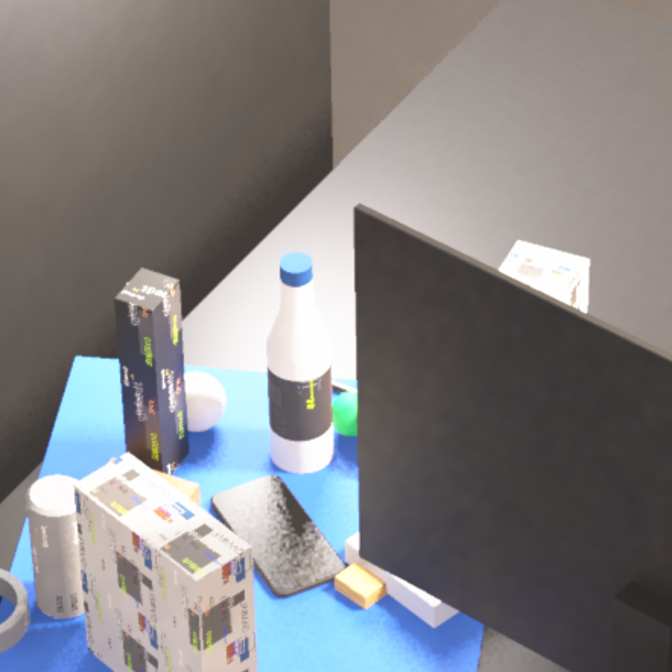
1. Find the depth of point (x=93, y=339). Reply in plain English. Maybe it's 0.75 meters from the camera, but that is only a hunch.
Depth: 3.98 meters.
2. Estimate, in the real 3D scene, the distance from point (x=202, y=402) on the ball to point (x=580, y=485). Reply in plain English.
They're about 0.63 meters apart.
